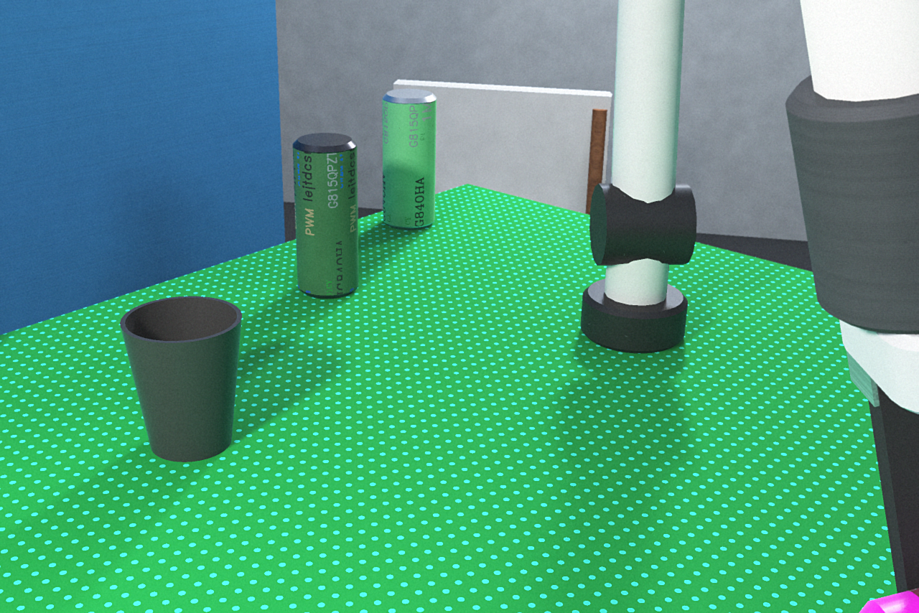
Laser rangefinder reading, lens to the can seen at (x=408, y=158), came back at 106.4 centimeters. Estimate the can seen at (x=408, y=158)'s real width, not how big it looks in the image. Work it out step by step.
Distance ≈ 106.4 cm, as given
Edge pixels: (383, 159), (435, 159)
Span in the image = 435 − 383 = 52 px
Focal length ≈ 1130 px
Actual span = distance × span in the image ÷ focal length = 106.4 × 52 ÷ 1130 = 4.9 cm
